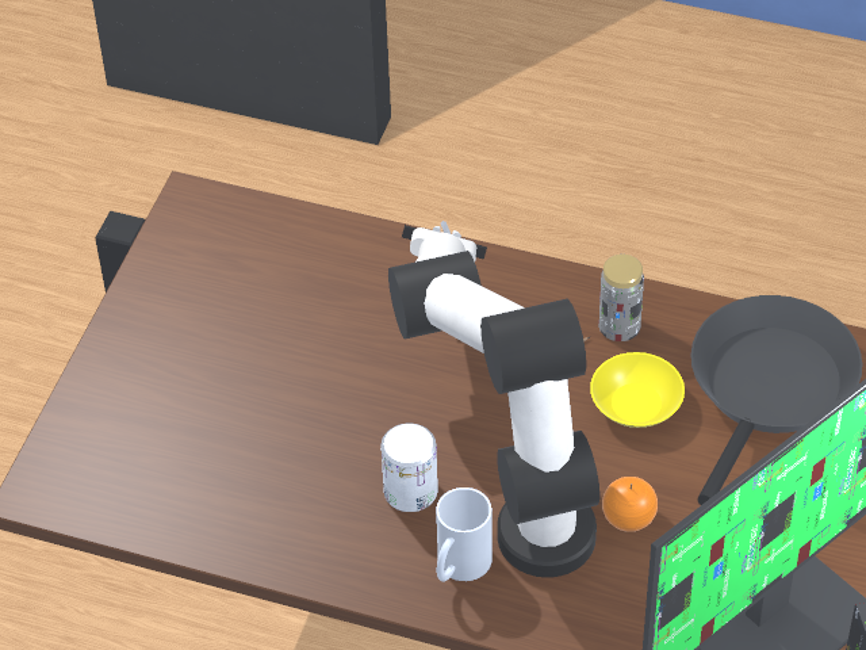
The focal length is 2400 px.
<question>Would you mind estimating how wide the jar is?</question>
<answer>0.06 m</answer>
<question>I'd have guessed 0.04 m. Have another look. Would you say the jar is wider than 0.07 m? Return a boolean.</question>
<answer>False</answer>
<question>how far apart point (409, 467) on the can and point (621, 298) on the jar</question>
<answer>0.42 m</answer>
